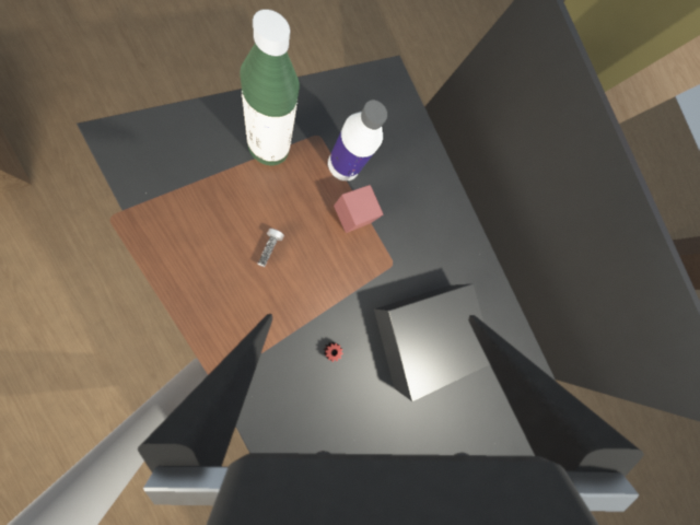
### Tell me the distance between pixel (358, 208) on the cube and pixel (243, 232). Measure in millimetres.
171

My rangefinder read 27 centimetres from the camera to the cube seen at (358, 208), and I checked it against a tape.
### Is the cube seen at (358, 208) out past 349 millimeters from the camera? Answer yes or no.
No.

